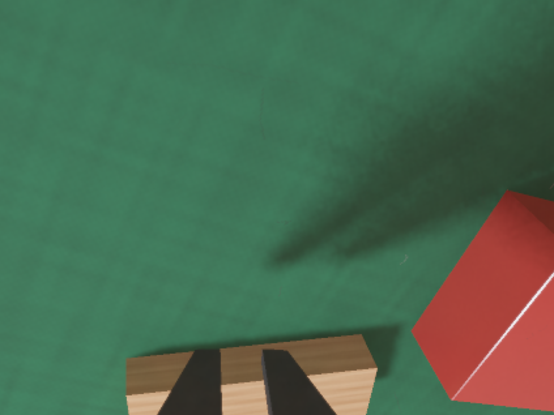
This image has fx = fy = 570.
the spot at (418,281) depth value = 19.6 centimetres
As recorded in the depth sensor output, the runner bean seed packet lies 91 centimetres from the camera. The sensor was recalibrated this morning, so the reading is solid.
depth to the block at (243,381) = 18.2 centimetres
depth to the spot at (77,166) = 14.6 centimetres
